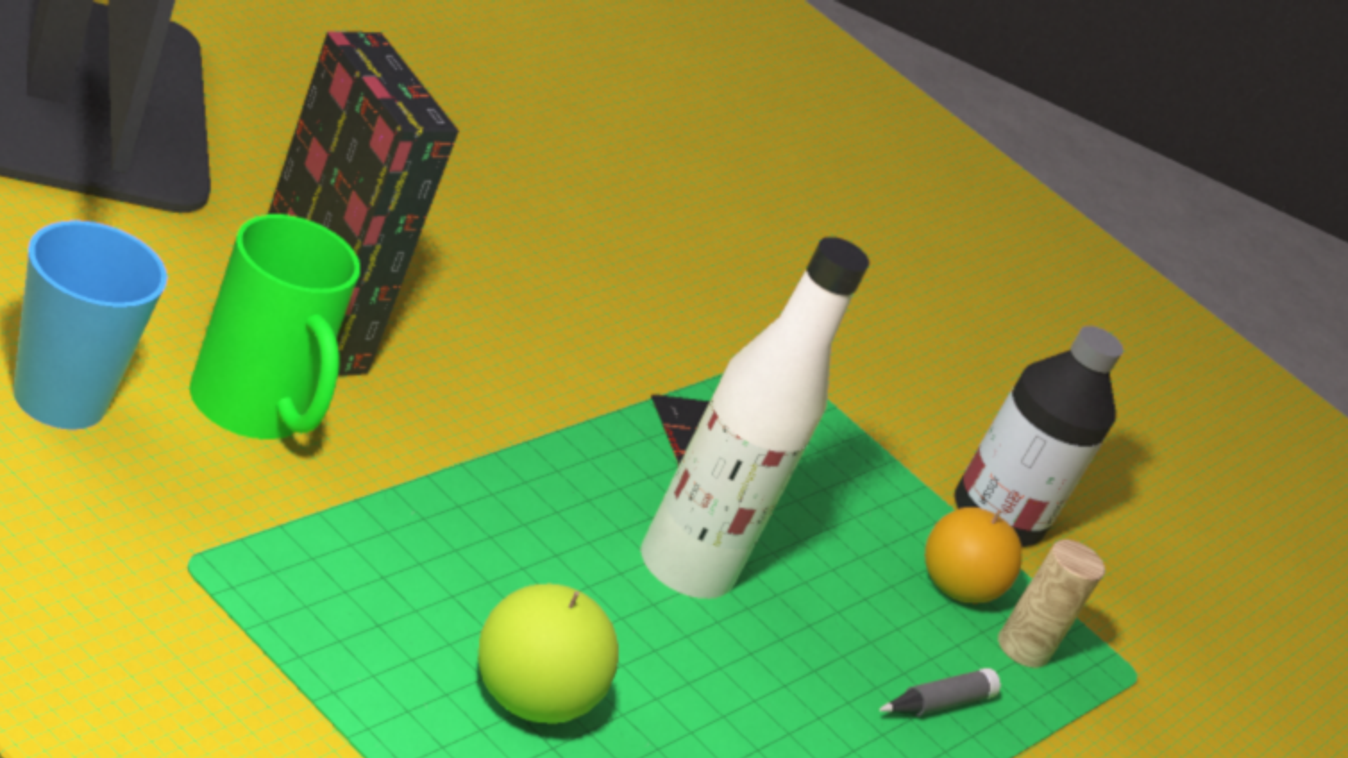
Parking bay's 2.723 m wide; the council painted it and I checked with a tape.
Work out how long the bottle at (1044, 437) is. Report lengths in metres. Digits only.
0.13
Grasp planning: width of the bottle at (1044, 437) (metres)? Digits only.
0.06
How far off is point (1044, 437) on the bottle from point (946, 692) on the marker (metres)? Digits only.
0.21
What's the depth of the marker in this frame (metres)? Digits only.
1.44
